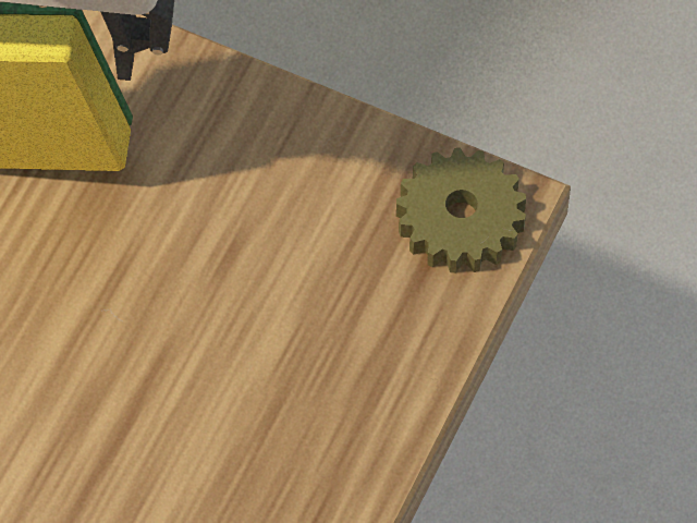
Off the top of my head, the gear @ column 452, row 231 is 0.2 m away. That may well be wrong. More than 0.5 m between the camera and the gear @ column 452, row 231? Yes.
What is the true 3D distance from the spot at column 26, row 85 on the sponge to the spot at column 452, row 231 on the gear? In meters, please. 0.2
